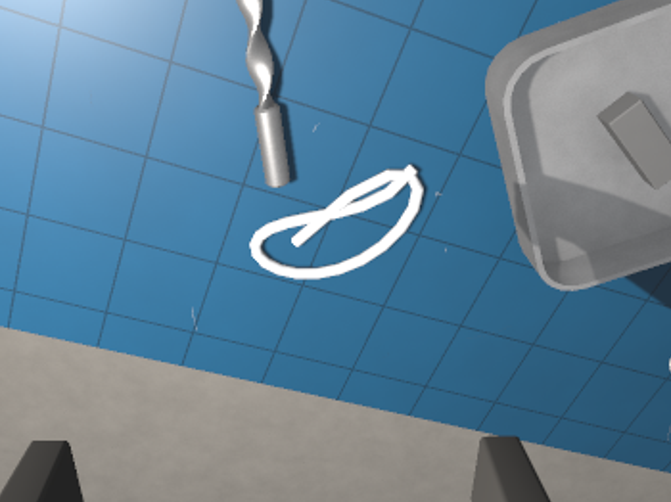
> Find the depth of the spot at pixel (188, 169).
Roughly 311 mm.
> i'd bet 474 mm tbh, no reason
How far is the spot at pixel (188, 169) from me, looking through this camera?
311 mm.
